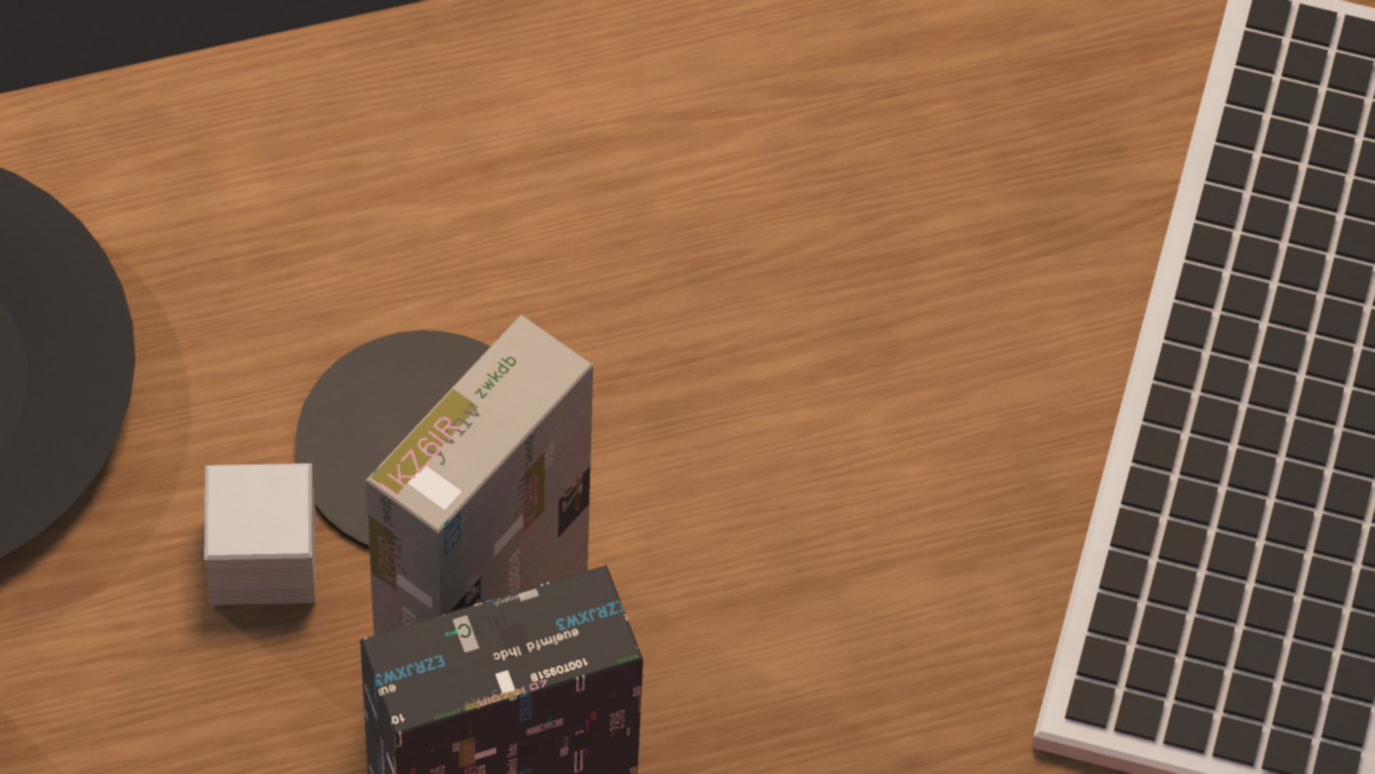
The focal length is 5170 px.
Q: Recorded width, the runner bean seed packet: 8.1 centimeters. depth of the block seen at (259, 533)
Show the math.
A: Physical size ≈ 4.1 cm
Edges: (204, 534), (314, 534)
Size in pixels = 314 - 204 = 110 px
Distance from the camera = focal length · physical size / size in pixels = 5170 · 4.1 / 110 = 192.7 cm
